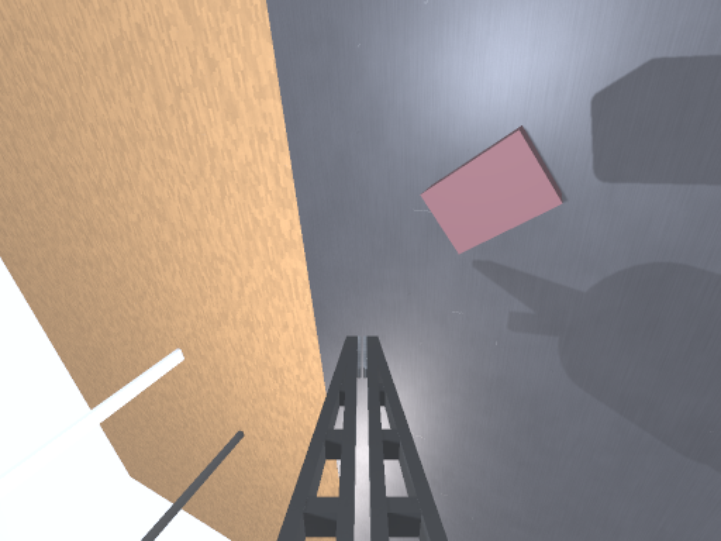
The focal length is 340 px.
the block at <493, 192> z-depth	9.1 in
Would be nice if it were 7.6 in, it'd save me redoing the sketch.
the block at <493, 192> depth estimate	9.1 in
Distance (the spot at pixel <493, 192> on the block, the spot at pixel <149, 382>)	106.9 in
